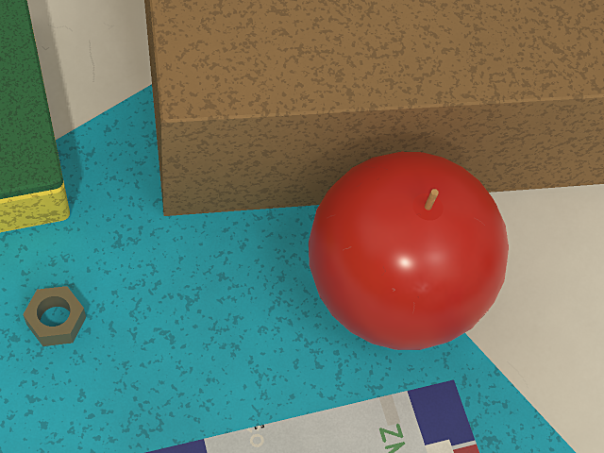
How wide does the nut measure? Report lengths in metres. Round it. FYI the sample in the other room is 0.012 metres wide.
0.02 metres
